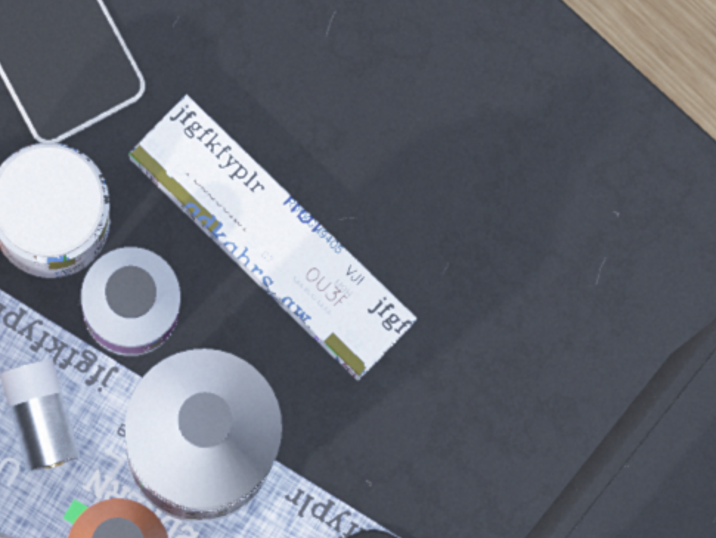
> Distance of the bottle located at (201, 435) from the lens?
3.32 m.
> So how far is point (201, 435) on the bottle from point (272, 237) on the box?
0.31 m.
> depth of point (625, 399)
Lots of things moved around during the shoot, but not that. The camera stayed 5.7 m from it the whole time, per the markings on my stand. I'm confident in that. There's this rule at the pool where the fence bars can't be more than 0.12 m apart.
5.7 m.
